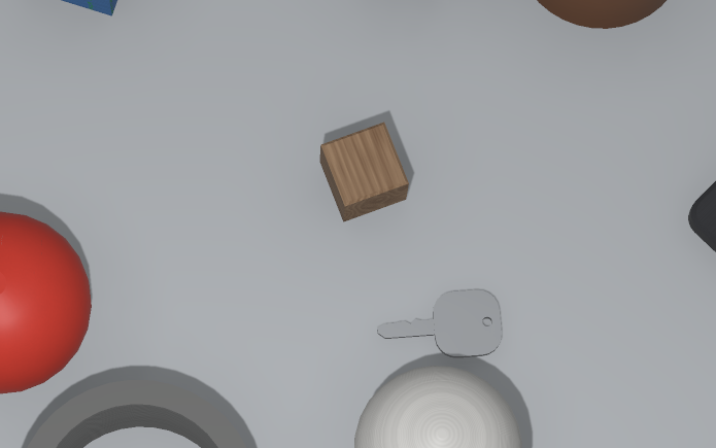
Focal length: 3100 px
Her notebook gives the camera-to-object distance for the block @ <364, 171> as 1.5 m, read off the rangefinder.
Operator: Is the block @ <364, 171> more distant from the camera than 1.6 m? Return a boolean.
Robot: false
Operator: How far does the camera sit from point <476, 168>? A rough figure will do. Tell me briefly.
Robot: The camera is 1.5 m from point <476, 168>.
